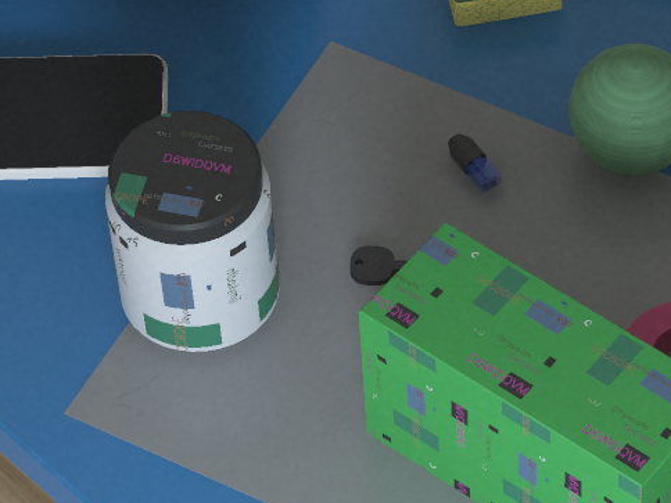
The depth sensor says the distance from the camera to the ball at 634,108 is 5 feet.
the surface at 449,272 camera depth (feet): 5
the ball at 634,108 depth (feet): 5
